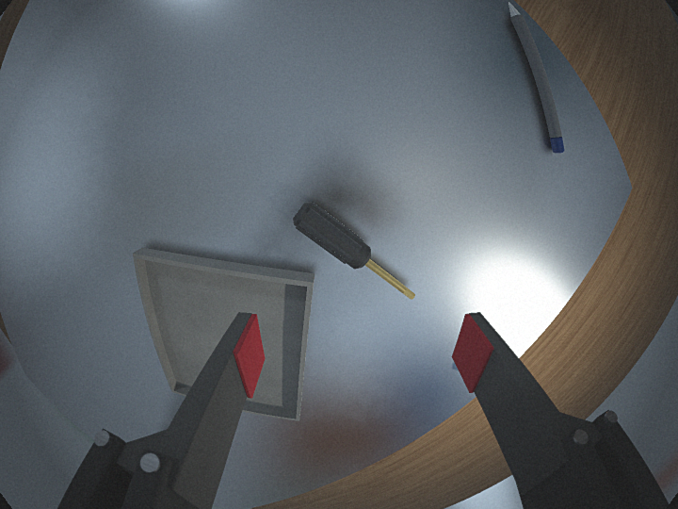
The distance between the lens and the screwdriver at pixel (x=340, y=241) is 16 cm.
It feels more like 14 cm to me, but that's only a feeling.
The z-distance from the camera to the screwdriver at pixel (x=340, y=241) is 16 cm.
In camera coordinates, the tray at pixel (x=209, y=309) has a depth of 19.6 cm.
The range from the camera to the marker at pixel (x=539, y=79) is 12.4 cm.
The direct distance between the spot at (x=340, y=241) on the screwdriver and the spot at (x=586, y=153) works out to 24.9 cm.
